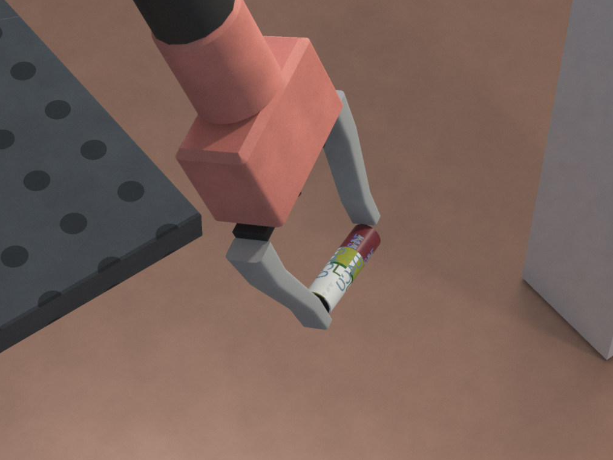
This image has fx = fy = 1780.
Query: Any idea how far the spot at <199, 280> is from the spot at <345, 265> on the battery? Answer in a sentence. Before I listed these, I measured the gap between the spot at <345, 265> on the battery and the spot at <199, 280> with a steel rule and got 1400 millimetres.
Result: The distance from the spot at <345, 265> on the battery to the spot at <199, 280> is 1400 millimetres.
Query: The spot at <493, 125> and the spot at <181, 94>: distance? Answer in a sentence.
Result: The spot at <493, 125> and the spot at <181, 94> are 454 millimetres apart.
